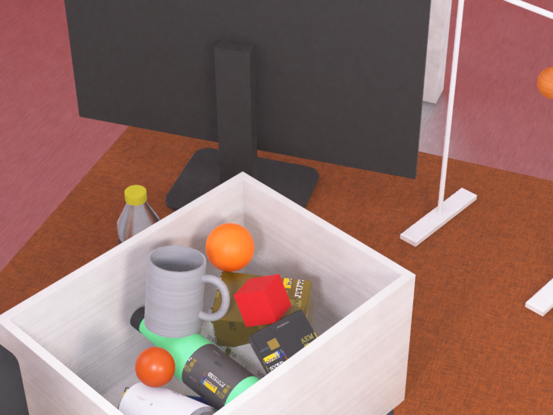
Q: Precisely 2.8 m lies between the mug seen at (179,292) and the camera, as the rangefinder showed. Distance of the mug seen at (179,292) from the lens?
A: 2.8 m
